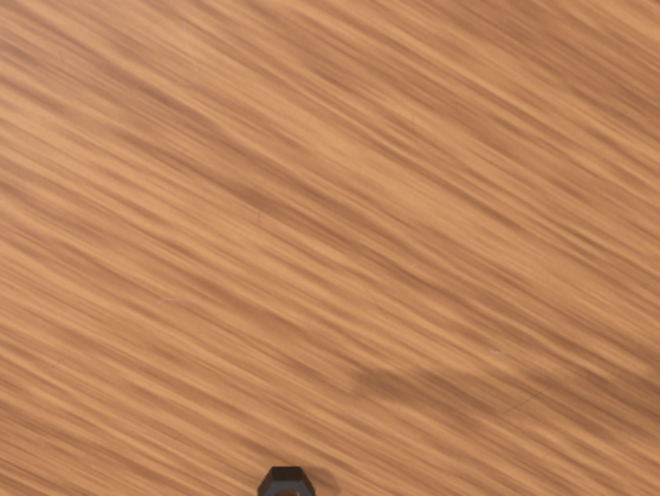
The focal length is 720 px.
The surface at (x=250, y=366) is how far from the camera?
It's about 22.4 cm away.
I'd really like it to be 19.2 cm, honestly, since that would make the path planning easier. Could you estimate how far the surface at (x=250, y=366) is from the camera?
Somewhere near 22.4 cm.
